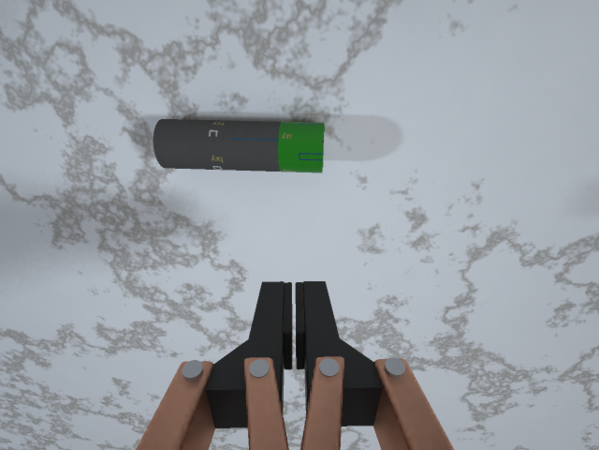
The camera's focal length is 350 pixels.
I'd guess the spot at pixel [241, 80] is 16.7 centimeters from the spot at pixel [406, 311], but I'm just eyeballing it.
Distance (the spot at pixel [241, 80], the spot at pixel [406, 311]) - 15.8 centimeters
